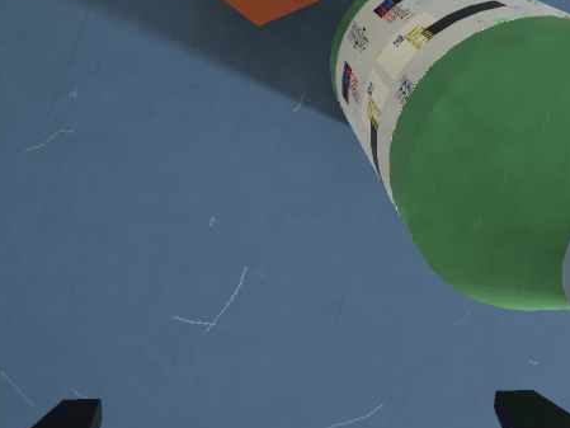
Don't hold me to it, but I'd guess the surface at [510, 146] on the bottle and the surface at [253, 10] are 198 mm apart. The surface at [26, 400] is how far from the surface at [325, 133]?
177 mm

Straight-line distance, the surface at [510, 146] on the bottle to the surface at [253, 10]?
127 mm

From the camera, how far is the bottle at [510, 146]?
158 mm

